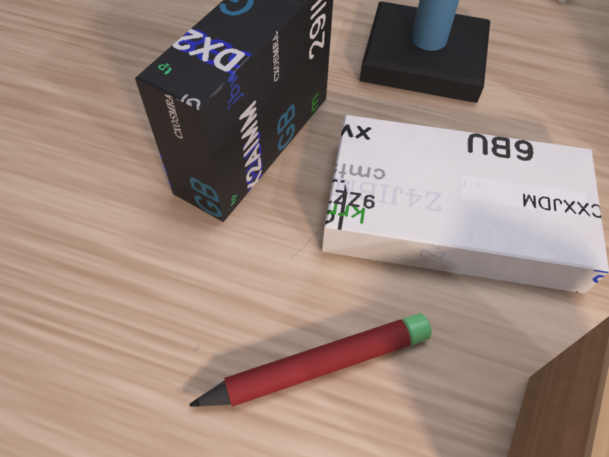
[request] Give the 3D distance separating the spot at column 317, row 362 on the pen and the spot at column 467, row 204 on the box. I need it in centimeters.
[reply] Just about 8.6 cm.
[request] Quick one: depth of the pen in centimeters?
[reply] It's roughly 19 cm from the lens.
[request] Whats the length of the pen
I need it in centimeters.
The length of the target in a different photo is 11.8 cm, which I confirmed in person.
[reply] It's 9.1 cm long.
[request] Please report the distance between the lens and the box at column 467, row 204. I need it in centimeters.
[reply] Maybe 21.3 cm.
